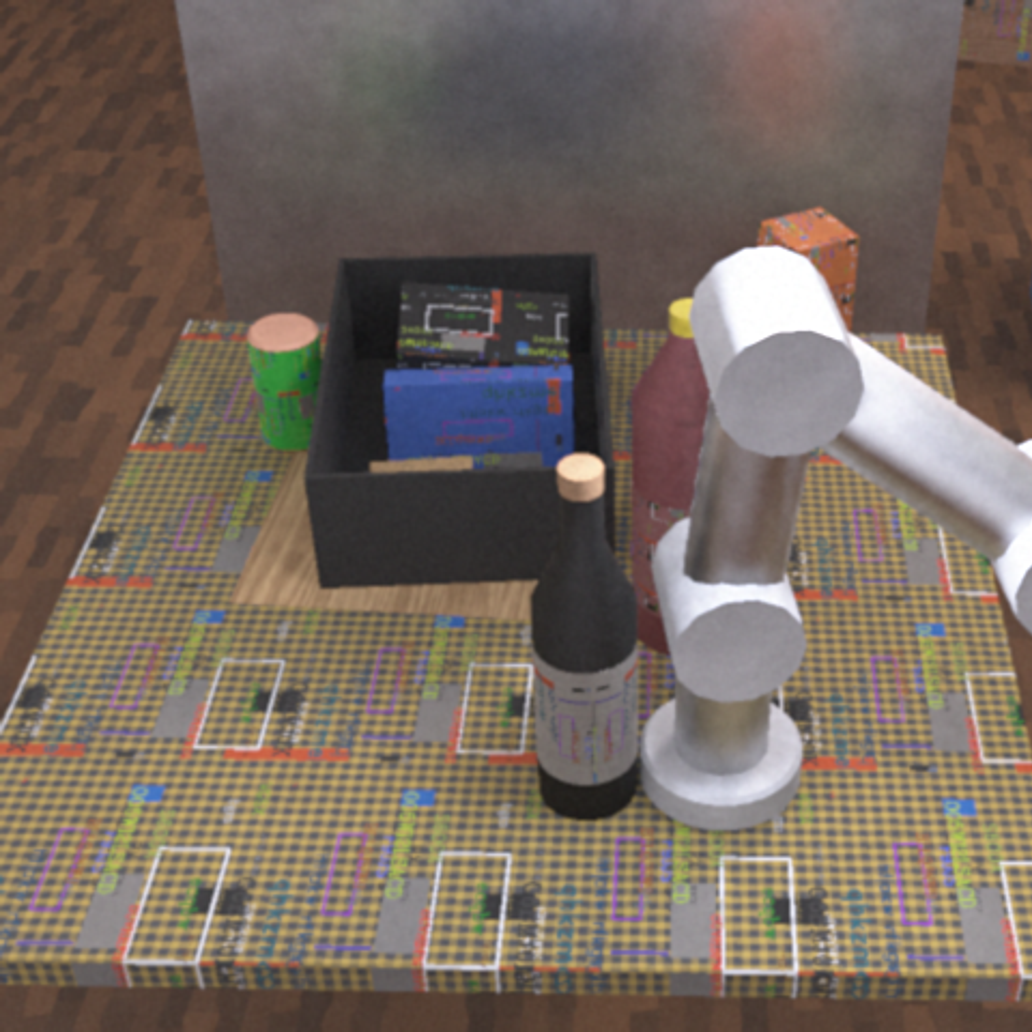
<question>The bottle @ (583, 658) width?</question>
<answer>7.3 centimetres wide.</answer>
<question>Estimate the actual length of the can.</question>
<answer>I'd say 13.2 centimetres.</answer>
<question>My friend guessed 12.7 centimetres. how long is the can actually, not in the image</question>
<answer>That's around 13.2 centimetres.</answer>
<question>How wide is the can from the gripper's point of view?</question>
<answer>5.8 centimetres wide.</answer>
